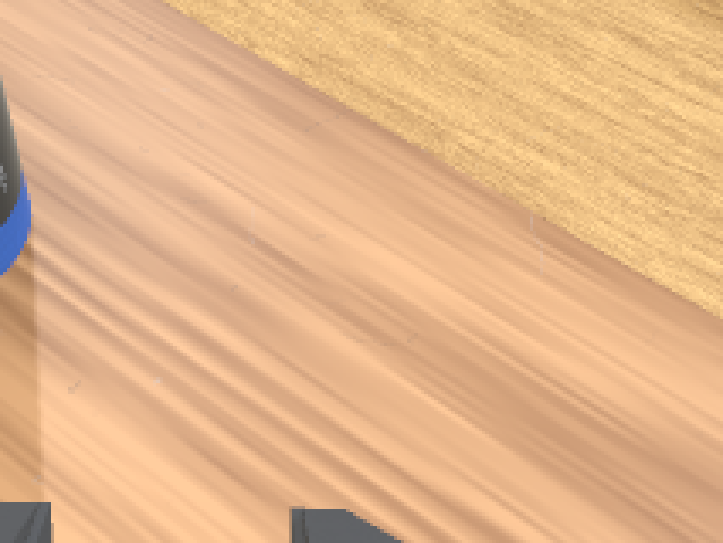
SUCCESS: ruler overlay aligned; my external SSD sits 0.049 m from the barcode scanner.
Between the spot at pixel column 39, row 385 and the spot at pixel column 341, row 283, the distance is 0.078 m.
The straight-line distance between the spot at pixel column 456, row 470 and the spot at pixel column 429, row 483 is 0.007 m.
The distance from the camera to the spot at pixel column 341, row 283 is 0.245 m.
